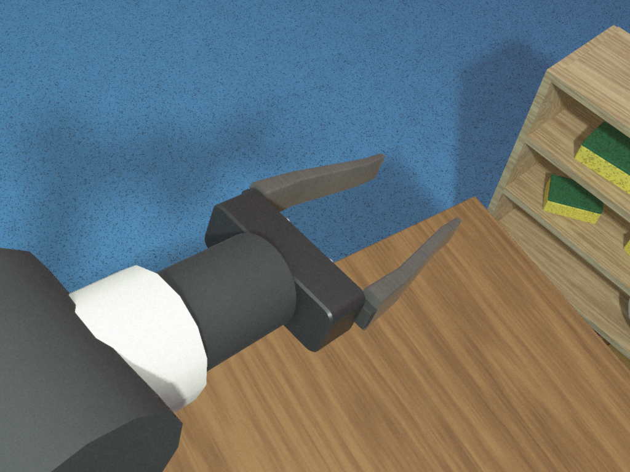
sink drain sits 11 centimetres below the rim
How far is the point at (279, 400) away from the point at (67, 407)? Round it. Around 50 centimetres
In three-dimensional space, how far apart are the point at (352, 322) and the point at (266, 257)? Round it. Around 6 centimetres
